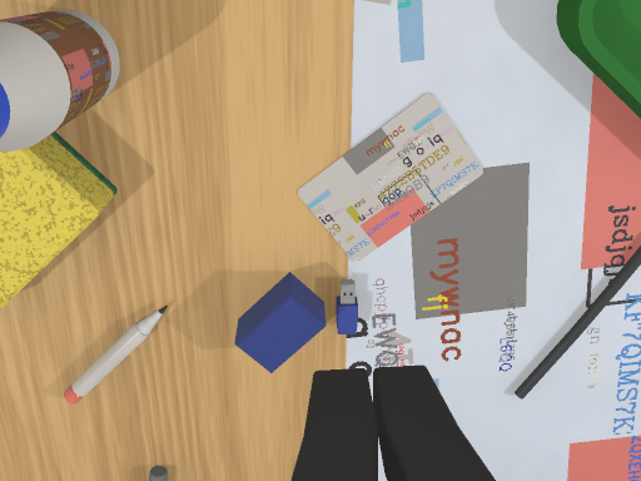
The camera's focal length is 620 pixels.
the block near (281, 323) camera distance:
0.33 meters
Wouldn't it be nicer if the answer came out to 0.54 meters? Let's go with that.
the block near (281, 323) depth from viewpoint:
0.33 meters
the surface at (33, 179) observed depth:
0.28 meters
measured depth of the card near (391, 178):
0.33 meters
